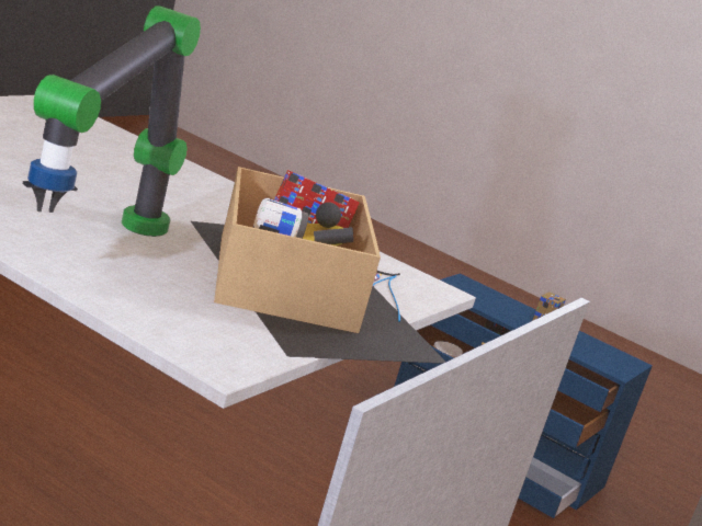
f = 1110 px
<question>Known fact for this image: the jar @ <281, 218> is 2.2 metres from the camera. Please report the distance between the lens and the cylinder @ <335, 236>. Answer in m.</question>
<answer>2.21 metres</answer>
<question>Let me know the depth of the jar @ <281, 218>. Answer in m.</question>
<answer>2.2 metres</answer>
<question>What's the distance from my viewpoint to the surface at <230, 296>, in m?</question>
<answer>2.12 metres</answer>
